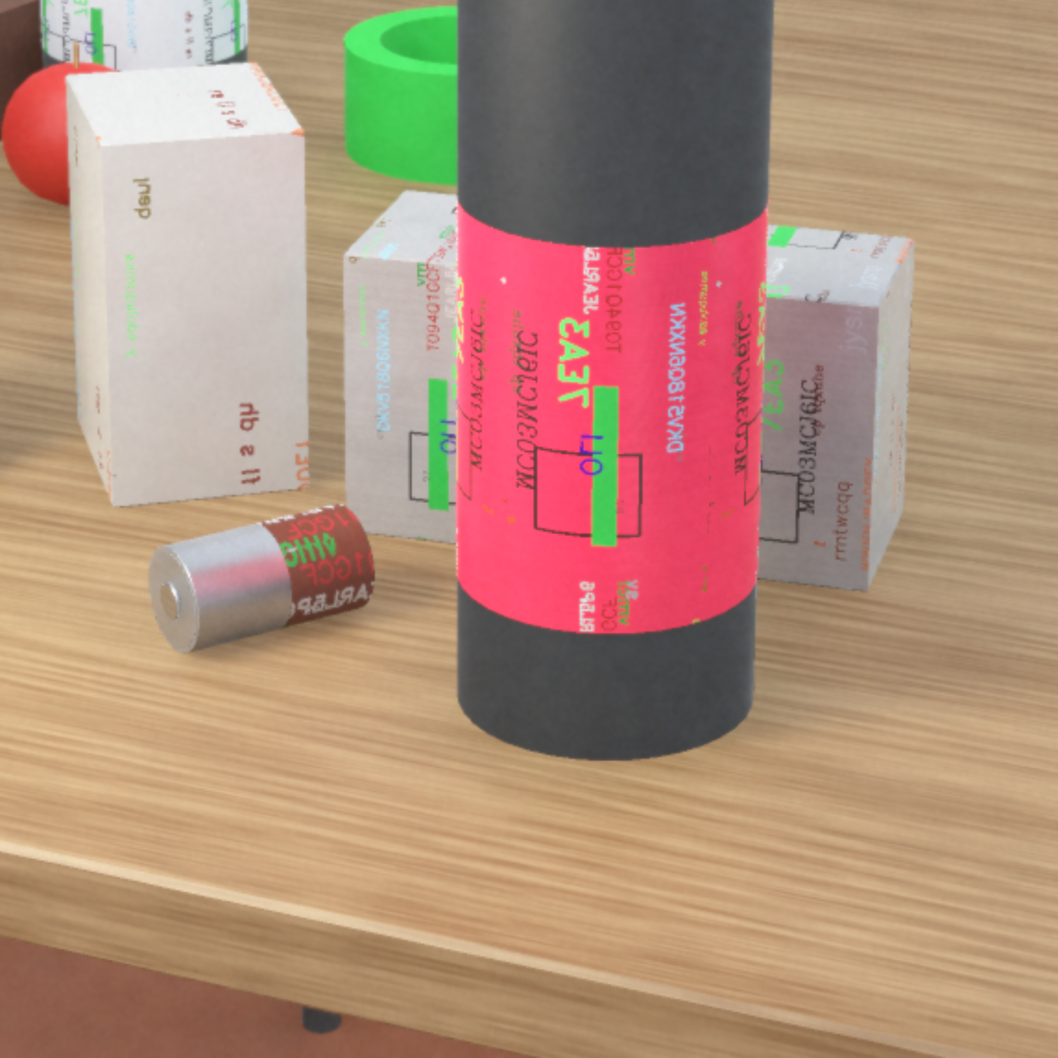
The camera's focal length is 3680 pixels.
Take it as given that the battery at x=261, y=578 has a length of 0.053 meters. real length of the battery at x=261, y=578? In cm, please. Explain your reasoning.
Physical span = 5.3 cm (as stated)
So the length is 5.3 cm.
